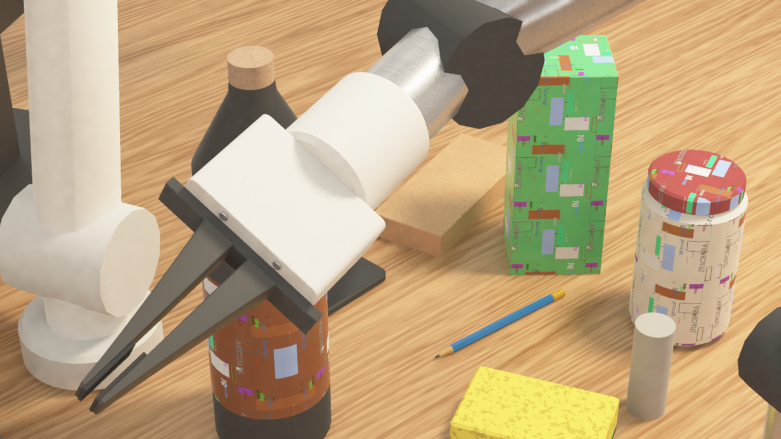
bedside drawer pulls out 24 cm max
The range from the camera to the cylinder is 110.9 cm.
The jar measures 8 cm across.
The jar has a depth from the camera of 114.8 cm.
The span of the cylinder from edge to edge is 2.9 cm.
